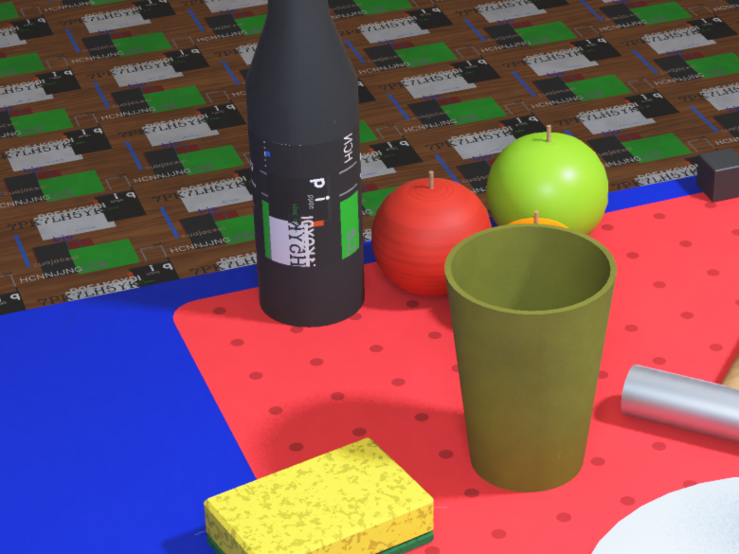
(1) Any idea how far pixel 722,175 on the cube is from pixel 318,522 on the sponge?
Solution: approx. 40.9 cm
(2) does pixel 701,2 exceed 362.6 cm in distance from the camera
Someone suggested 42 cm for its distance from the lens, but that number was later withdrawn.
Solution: no
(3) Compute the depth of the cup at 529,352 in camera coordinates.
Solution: approx. 98.5 cm
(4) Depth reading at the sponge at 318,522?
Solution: approx. 98.3 cm
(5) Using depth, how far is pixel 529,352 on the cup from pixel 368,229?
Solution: approx. 145.5 cm
